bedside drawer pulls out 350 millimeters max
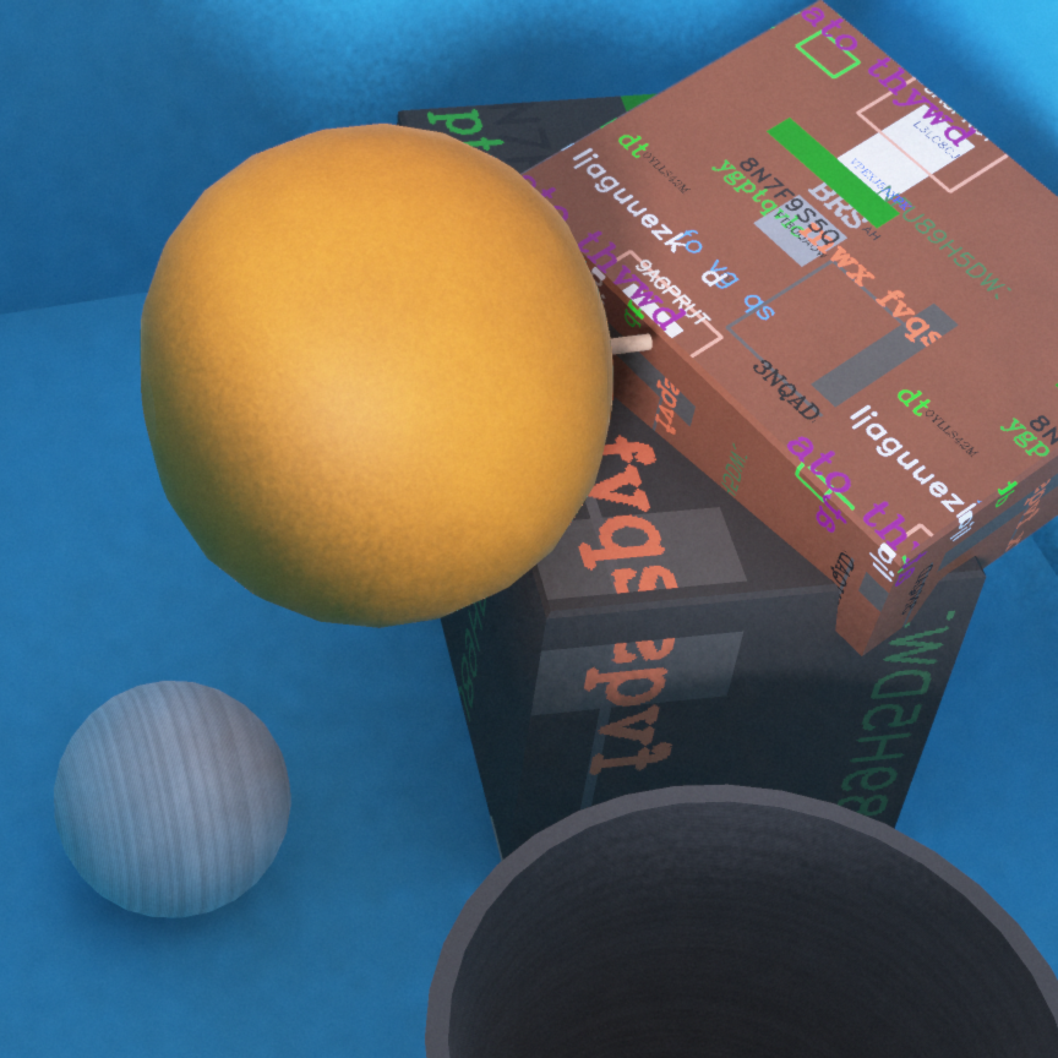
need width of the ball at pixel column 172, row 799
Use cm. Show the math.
Distance from the camera ≈ 39.0 cm
Opposite edges: (88, 883), (255, 716)
Apparent size = sqrt((255 - 88)^2 + (883 - 716)^2) = 236 px
Focal length ≈ 2360 px
True size = distance from the camera * apparent size / focal length = 39.0 * 236 / 2360 = 3.9 cm
